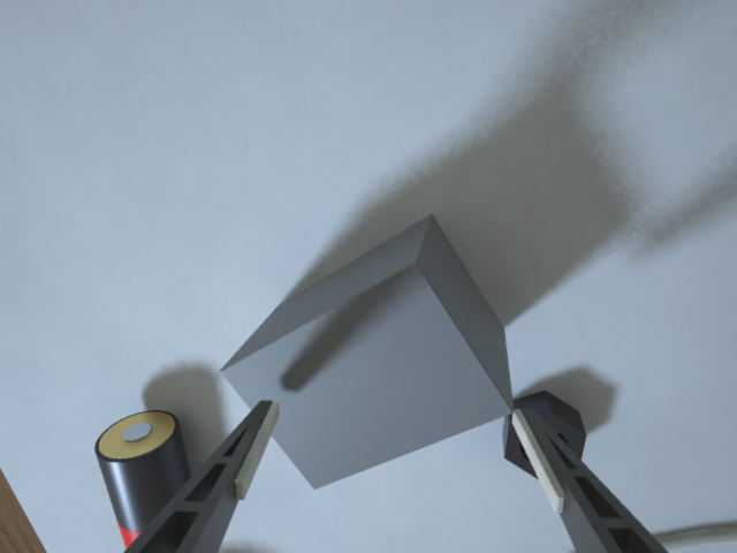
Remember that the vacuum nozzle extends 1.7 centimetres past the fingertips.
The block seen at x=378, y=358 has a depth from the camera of 12.8 centimetres.
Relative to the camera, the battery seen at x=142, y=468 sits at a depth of 19.2 centimetres.
